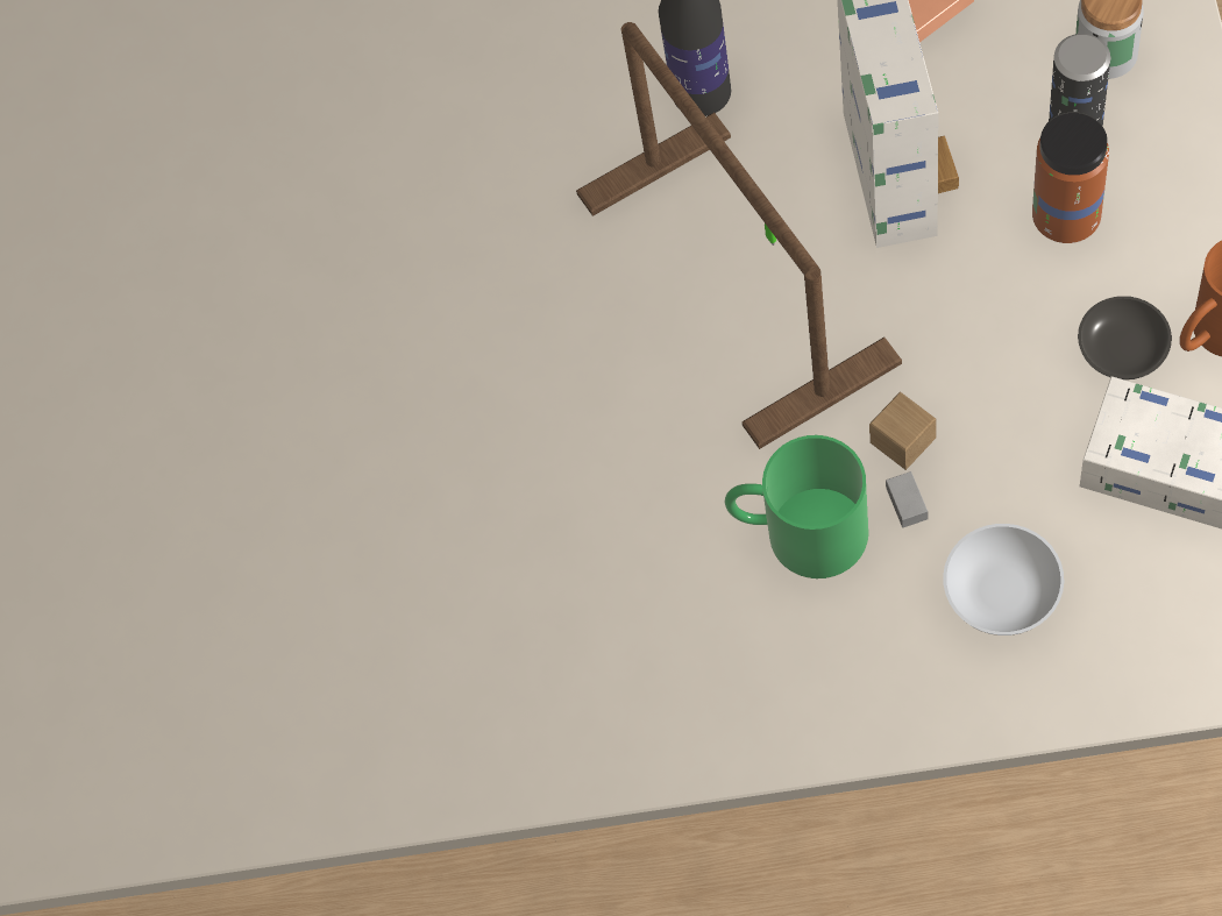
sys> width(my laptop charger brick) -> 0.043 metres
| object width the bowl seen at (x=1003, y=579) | 0.1 metres |
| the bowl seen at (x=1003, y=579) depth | 2.3 metres |
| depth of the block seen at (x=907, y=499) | 2.3 metres |
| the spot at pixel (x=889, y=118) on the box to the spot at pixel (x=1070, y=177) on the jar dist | 0.2 metres |
